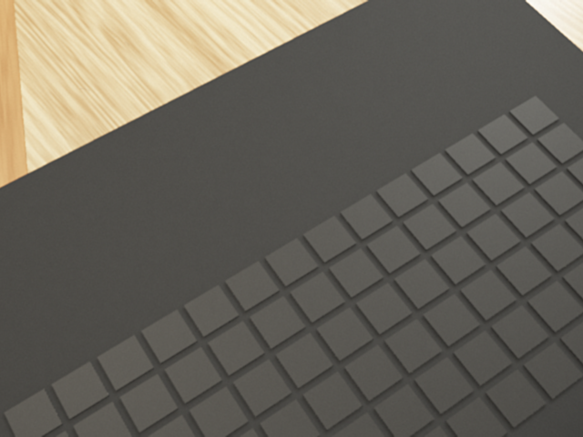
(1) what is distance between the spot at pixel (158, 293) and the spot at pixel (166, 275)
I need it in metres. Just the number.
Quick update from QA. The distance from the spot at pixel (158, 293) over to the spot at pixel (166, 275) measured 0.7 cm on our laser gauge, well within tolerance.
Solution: 0.007
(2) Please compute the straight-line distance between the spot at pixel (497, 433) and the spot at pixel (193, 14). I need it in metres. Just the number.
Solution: 0.217
